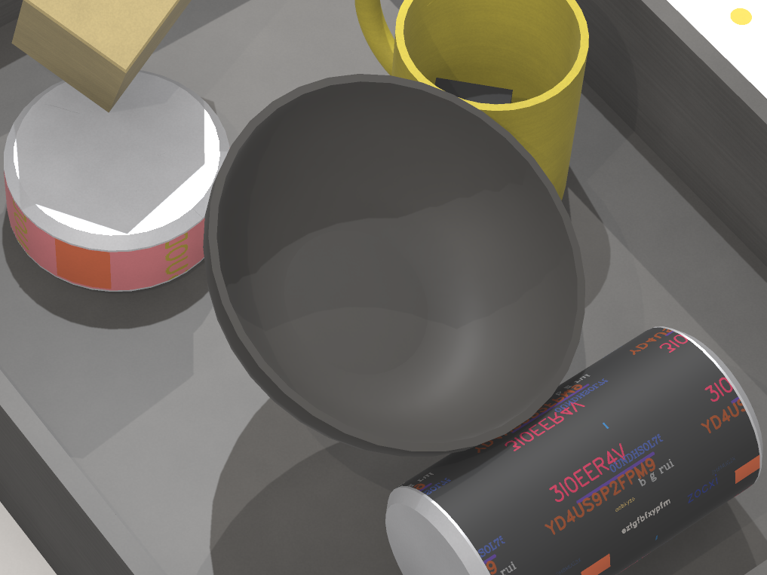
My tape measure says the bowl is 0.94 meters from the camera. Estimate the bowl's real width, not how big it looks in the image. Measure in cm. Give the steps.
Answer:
Distance from the camera = 94.0 cm (from the question)
Opposite edges: (248, 123), (535, 410)
Span in pixels = √((535 - 248)² + (410 - 123)²) = 406 px
Focal length ≈ 3100 px
Physical span = distance from the camera · span in pixels / focal length = 94.0 · 406 / 3100 = 12.3 cm
